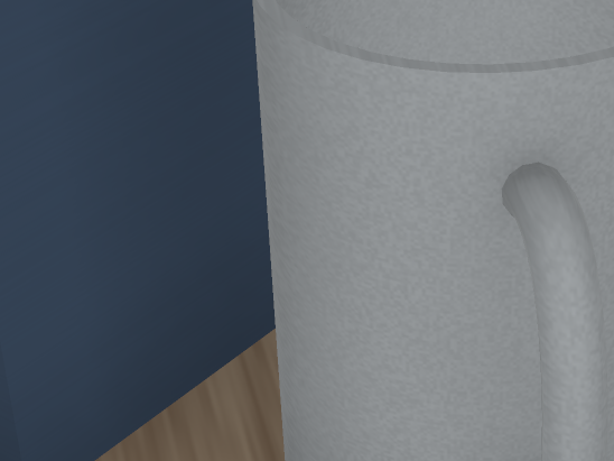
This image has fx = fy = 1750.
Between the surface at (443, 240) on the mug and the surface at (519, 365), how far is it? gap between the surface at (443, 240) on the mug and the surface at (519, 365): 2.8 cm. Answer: 2.8 cm
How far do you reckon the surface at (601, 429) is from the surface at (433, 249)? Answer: approx. 4.4 cm
